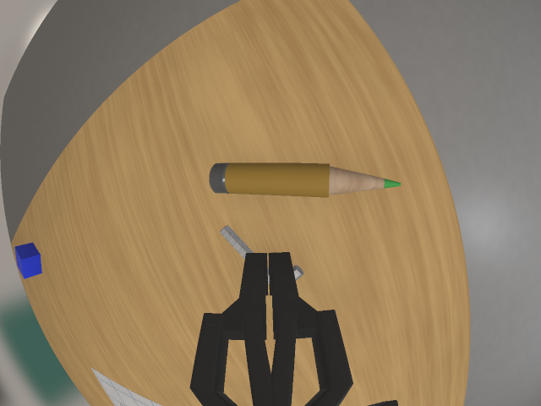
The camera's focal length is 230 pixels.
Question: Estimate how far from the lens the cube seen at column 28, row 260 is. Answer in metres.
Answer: 0.185m

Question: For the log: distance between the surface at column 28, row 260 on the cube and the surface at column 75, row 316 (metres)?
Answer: 0.106m

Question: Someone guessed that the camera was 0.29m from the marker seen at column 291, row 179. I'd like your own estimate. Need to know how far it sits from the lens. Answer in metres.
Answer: 0.098m

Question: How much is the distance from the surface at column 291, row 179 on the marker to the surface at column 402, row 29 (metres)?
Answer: 1.134m

